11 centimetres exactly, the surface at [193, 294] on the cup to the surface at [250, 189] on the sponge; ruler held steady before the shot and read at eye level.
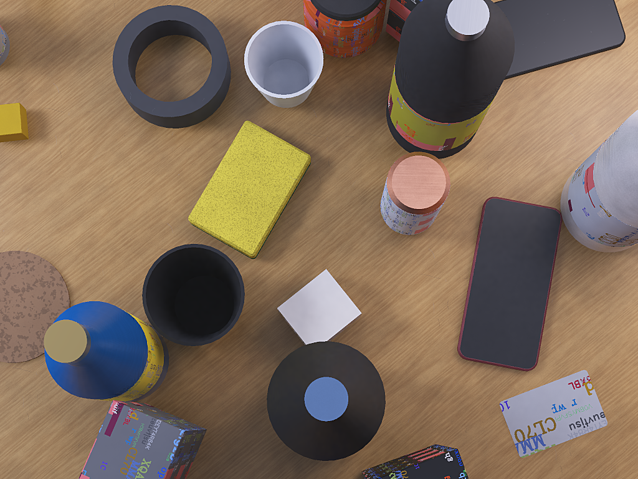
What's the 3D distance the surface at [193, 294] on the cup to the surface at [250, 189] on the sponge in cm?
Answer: 11 centimetres
